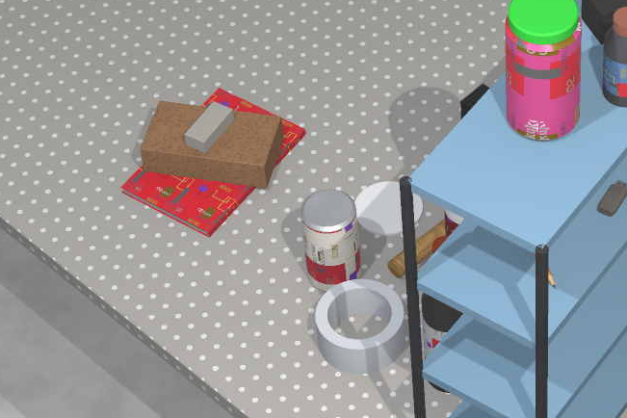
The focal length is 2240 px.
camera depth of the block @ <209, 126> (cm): 281
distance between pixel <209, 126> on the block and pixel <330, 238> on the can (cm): 27
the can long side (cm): 12
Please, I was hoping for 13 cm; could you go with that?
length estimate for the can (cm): 12
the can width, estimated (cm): 6
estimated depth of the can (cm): 264
